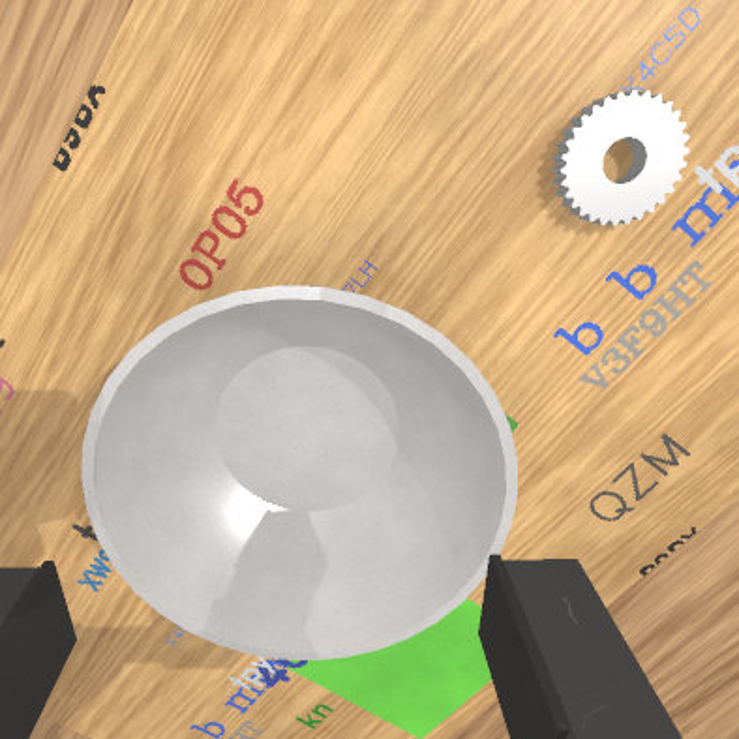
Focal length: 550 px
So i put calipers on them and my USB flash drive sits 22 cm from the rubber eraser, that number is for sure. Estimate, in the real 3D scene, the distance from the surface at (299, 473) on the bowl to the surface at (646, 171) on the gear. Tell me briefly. Roughly 13.3 cm in a straight line.
